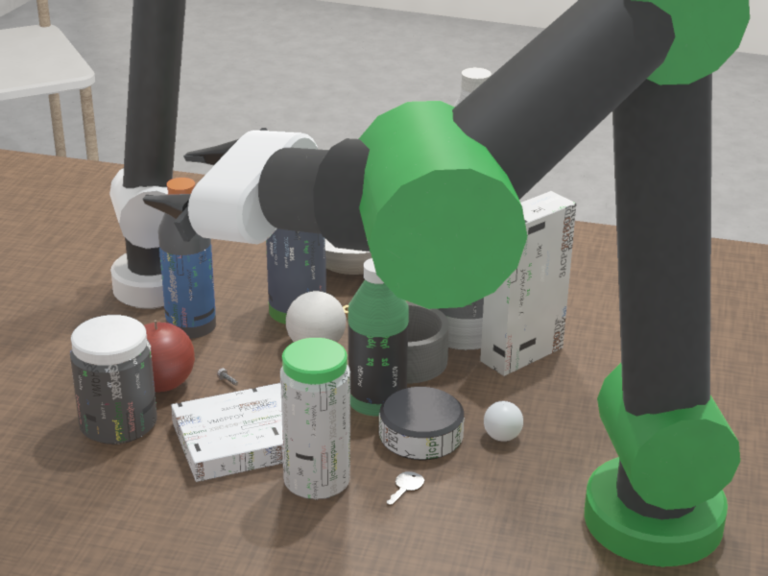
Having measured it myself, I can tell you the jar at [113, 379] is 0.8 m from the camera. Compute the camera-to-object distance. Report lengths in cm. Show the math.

Depth = 80.0 cm, as given
No estimate is needed, so the answer is 80.0 cm.
